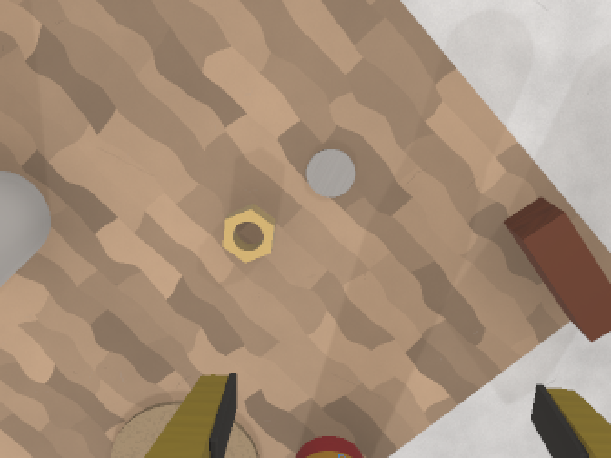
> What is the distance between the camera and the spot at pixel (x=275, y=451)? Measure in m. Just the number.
0.368
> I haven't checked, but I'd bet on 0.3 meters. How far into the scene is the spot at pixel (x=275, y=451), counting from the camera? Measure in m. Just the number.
0.368
